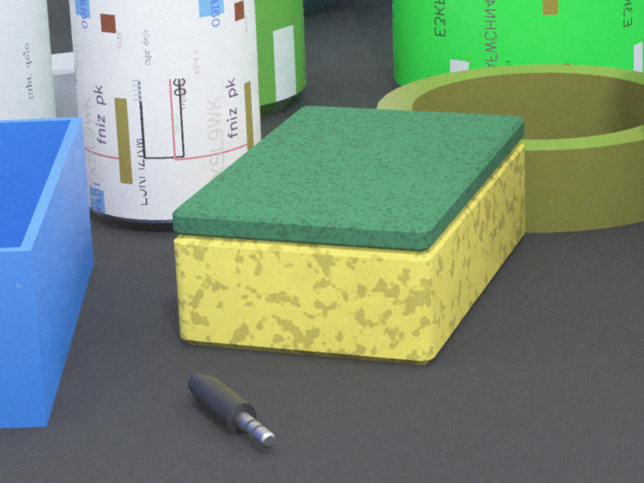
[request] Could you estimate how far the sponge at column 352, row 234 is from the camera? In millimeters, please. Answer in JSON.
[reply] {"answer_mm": 488}
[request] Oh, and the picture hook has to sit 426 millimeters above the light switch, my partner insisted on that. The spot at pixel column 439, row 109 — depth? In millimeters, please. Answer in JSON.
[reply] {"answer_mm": 649}
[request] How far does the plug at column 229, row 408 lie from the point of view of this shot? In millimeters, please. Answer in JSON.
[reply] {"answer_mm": 460}
